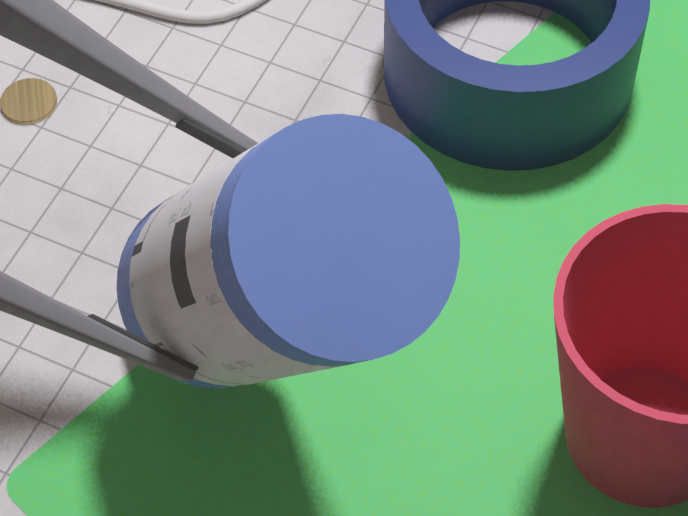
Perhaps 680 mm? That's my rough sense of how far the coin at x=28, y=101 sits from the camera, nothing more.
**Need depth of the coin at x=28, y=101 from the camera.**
651 mm.

